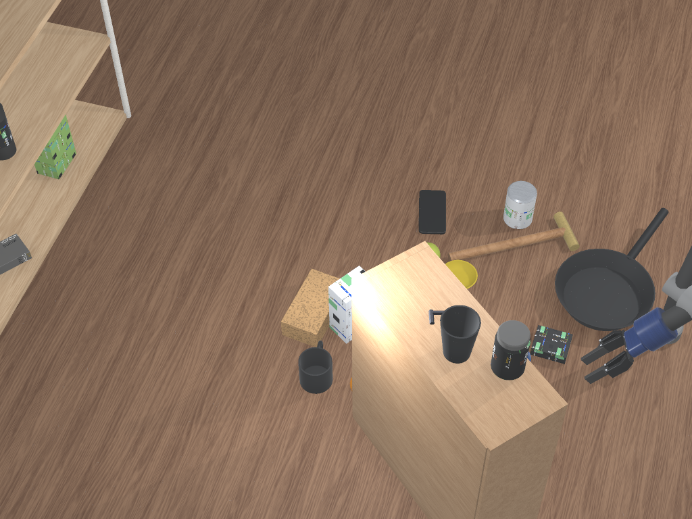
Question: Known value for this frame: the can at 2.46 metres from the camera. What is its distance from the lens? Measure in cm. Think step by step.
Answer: Distance from the camera ~ 246.0 cm (your figure)
There's nothing to calculate: the depth is 246.0 cm.
